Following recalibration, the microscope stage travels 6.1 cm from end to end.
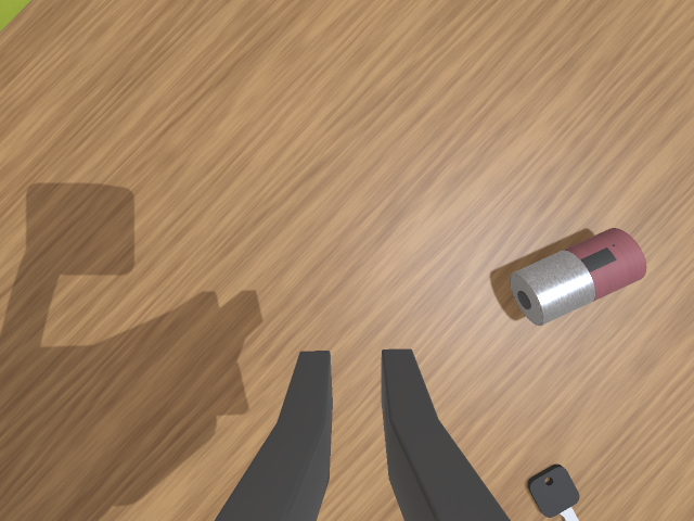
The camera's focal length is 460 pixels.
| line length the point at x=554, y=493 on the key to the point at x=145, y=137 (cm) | 25.2 |
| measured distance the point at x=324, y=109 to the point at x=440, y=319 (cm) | 11.2 |
